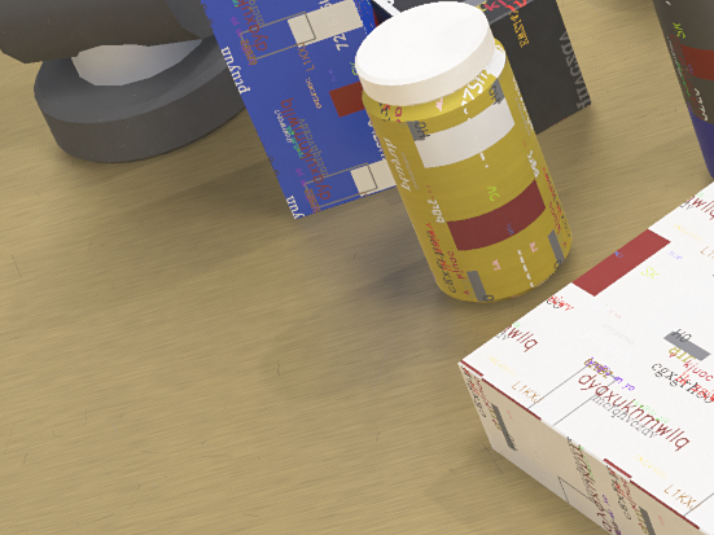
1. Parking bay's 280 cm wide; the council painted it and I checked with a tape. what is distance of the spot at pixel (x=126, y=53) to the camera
143.4 cm
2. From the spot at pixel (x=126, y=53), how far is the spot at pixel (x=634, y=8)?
27.4 cm
